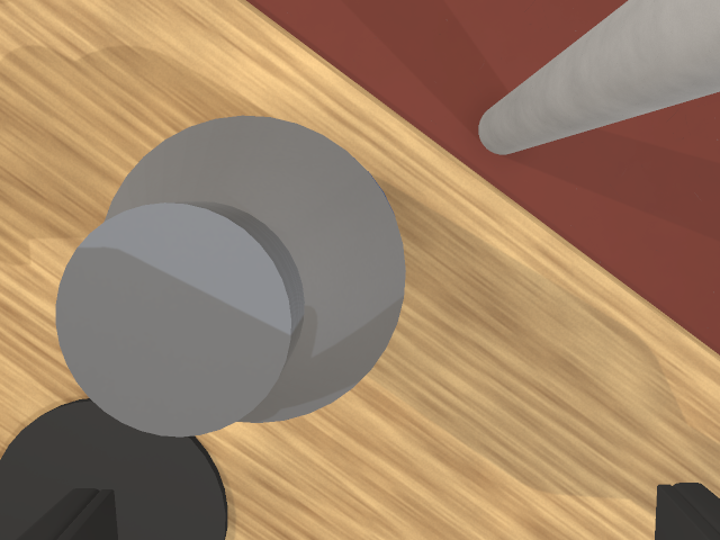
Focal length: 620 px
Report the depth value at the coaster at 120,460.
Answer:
23.5 cm
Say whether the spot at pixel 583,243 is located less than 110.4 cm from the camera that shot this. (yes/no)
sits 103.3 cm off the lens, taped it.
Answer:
yes
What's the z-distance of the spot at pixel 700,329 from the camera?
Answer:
104.4 cm
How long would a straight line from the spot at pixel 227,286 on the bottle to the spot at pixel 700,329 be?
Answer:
114.4 cm
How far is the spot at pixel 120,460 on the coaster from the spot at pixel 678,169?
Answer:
102.8 cm
